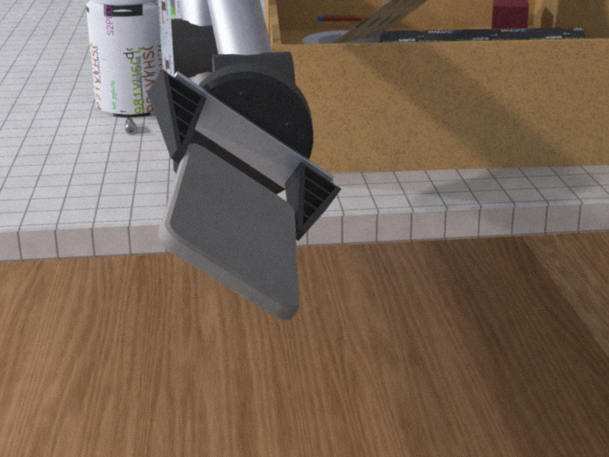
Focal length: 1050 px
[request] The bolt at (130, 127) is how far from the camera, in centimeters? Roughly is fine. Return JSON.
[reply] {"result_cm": 108}
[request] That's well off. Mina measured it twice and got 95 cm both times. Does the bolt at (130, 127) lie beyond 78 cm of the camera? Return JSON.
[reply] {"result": true}
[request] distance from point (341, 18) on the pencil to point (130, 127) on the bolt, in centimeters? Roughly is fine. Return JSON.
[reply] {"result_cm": 27}
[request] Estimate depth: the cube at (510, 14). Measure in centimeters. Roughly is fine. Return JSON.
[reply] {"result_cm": 125}
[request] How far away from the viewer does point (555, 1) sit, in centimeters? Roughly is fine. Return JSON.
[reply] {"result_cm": 124}
